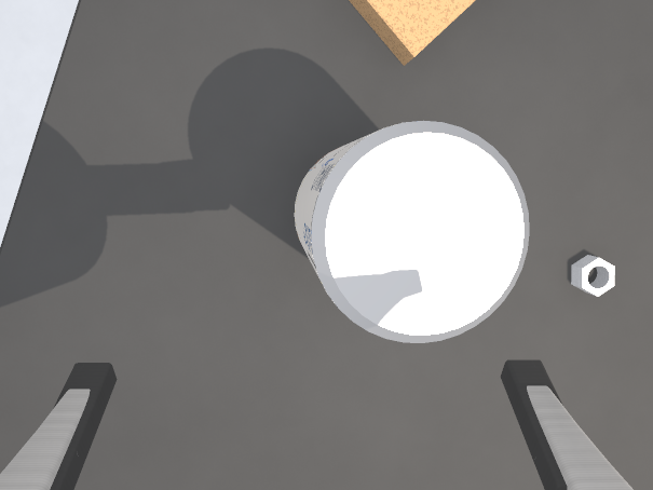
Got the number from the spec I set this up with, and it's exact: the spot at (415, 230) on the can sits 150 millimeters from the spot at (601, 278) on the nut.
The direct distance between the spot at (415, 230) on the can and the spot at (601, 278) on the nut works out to 150 millimeters.
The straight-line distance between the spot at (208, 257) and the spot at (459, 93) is 133 millimeters.
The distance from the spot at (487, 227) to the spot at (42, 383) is 198 millimeters.
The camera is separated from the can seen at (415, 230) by 134 millimeters.
